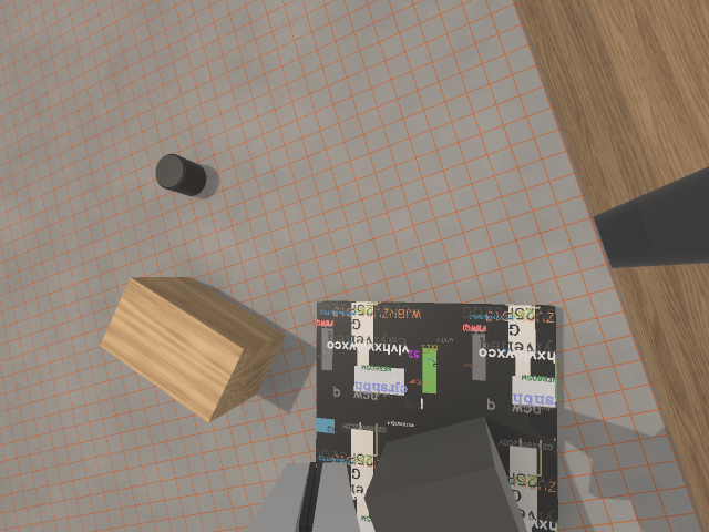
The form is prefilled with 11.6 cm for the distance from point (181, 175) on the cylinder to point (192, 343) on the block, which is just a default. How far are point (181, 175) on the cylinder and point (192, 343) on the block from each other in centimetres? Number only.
11.4
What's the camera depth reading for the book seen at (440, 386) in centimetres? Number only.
22.3
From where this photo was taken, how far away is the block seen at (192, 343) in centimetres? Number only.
21.8
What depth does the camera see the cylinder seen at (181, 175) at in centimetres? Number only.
25.7
